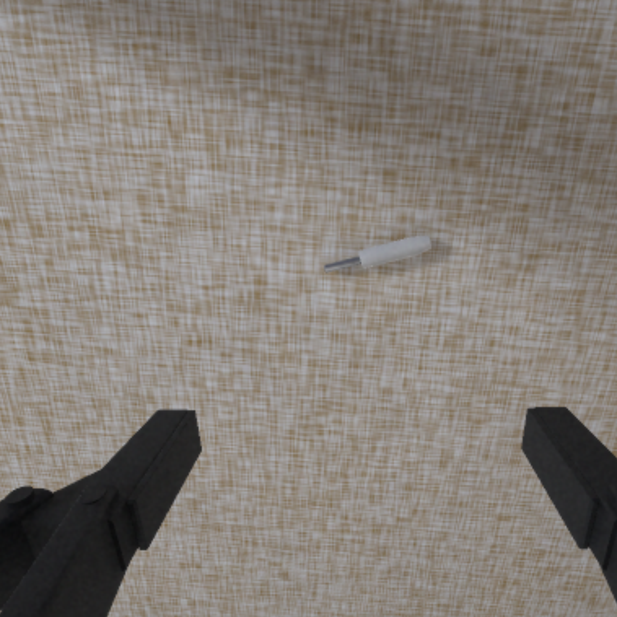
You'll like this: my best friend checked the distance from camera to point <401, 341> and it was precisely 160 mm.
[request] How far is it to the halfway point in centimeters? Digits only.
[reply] 8
